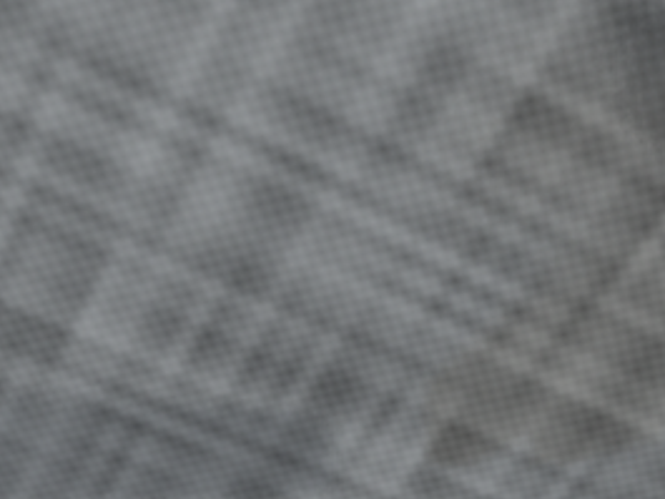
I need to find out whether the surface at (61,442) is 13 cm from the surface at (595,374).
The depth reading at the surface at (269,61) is 11.3 cm.
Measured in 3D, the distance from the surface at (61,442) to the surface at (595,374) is 7.8 cm.
